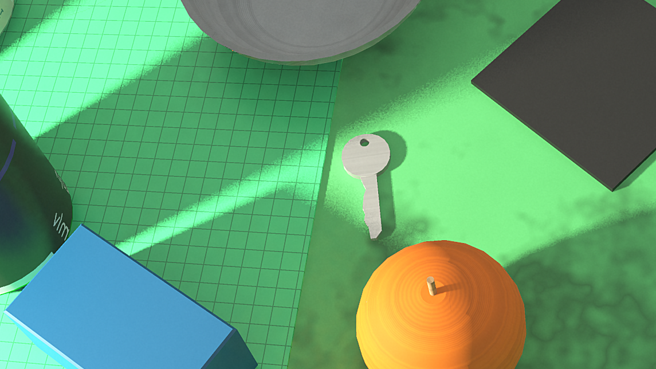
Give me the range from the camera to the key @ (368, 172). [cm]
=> 51.5 centimetres
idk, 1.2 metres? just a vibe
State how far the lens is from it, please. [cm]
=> 51.5 centimetres
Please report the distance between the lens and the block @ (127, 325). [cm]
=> 45.9 centimetres
